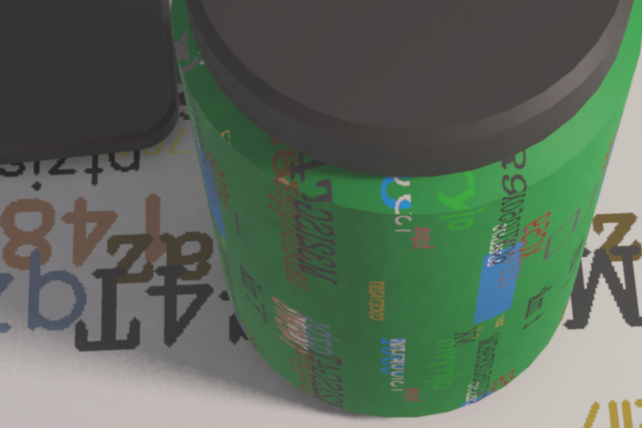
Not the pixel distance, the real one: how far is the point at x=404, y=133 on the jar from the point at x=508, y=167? 0.024 m.
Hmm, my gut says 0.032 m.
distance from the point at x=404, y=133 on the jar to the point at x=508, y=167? 0.024 m.
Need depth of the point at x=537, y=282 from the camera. 0.322 m.
